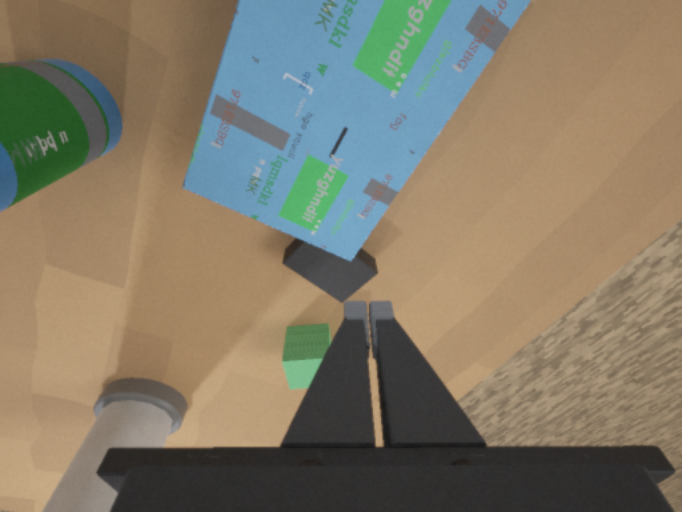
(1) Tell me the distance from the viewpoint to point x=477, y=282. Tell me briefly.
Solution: It's about 11.3 inches away.
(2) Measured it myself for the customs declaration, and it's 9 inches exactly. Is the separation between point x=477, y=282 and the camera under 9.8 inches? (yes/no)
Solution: yes
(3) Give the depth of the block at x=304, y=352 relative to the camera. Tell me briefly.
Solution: That's 8.9 inches.
